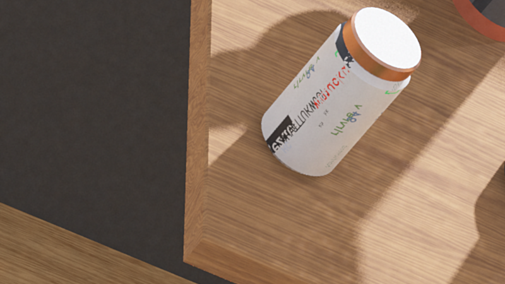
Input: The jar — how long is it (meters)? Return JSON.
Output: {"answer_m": 0.13}
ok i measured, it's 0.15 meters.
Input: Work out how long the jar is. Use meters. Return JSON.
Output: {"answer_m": 0.15}
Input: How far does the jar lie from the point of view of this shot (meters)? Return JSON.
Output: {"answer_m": 2.61}
